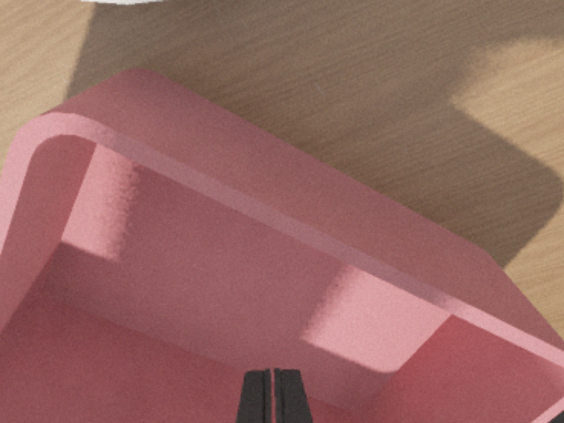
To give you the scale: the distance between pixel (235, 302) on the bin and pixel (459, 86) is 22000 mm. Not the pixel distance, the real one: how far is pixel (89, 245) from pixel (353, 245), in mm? Approximately 133 mm
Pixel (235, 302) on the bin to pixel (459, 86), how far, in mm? About 143 mm, going by the photo. Is 22000 mm a typo?
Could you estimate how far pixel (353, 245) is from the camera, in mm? Approximately 124 mm
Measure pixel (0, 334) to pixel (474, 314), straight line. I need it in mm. Approximately 178 mm
